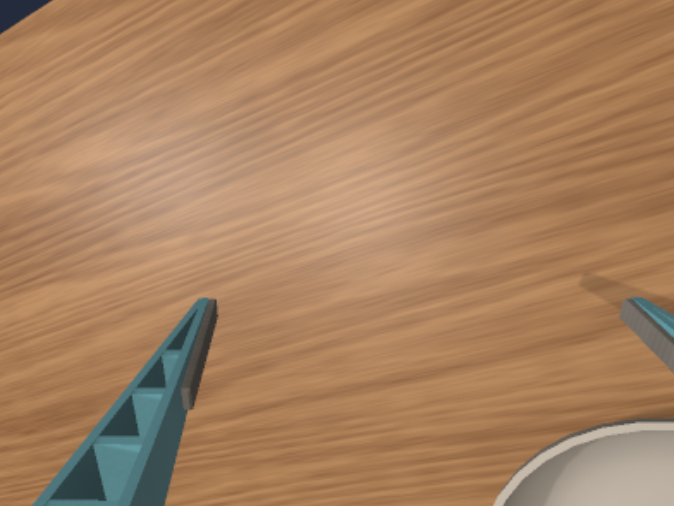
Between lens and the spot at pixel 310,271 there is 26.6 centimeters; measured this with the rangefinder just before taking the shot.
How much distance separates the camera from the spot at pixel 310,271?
26.6 centimeters
